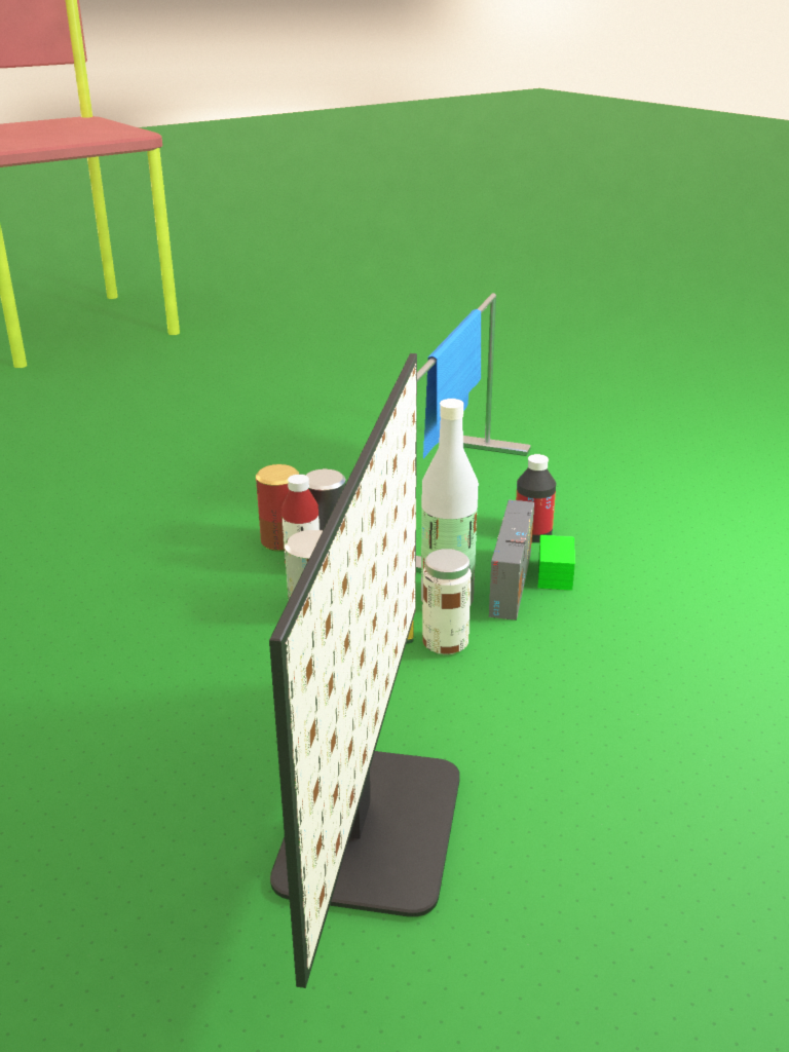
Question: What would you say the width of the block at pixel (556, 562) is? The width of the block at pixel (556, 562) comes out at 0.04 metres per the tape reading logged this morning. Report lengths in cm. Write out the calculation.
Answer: Actual size ≈ 4.0 cm (as stated)
Answer: 4.0 cm
